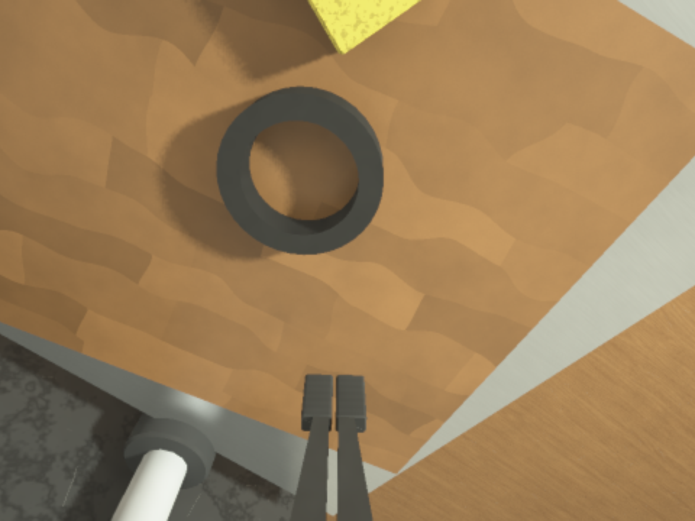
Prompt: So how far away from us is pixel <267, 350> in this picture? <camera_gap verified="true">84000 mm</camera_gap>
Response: About 386 mm, going by the photo. Is 84000 mm a typo?

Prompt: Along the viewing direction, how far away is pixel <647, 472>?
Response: ~1485 mm

